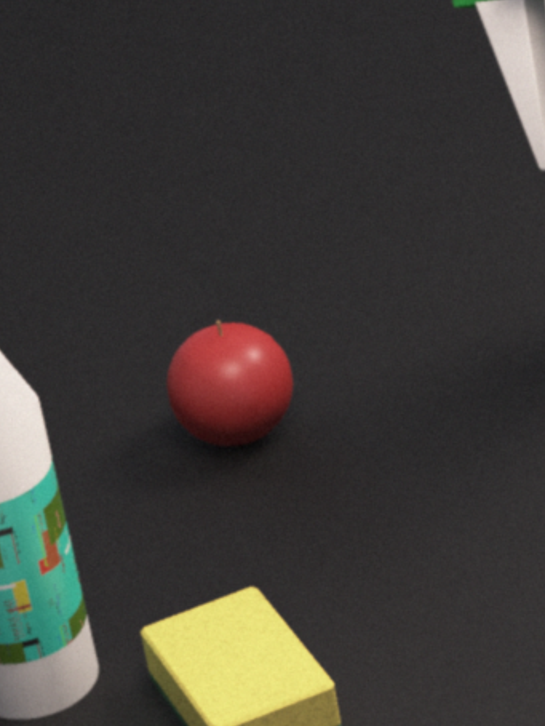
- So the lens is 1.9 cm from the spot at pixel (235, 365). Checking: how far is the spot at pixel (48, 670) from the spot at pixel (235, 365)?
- Approx. 0.28 meters.
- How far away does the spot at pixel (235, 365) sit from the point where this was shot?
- 1.9 cm can't be right. It looks like about 1.93 meters.
